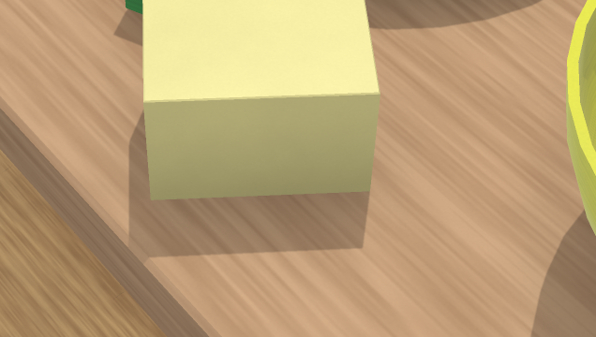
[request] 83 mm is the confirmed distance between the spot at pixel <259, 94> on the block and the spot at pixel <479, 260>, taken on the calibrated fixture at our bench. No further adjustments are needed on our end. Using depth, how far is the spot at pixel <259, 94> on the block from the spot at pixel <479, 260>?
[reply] 83 mm.
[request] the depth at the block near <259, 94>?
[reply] 394 mm.
